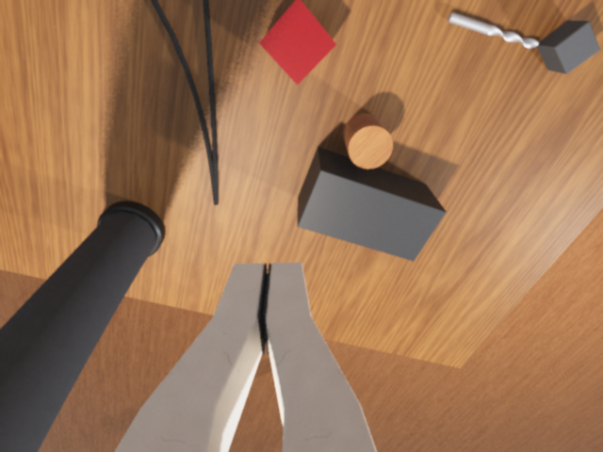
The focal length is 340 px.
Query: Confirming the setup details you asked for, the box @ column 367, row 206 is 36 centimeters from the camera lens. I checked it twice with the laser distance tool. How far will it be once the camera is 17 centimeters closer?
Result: 19 centimeters
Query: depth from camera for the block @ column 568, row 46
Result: 31.7 centimeters
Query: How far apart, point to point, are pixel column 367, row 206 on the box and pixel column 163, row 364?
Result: 197.8 centimeters
